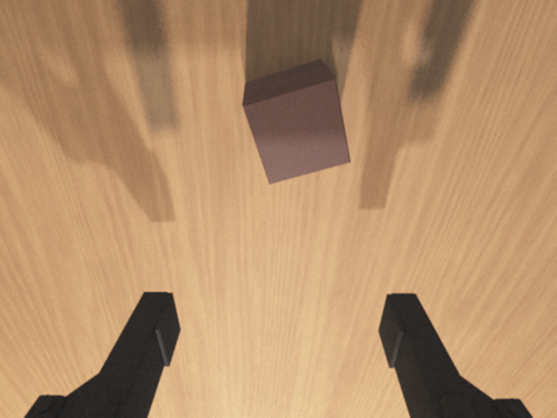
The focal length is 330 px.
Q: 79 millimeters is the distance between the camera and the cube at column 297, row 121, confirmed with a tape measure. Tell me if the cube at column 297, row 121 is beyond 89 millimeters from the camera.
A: Nope.
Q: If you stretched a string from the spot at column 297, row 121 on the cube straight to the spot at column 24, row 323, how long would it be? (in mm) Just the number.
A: 151
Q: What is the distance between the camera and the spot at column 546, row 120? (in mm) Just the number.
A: 105
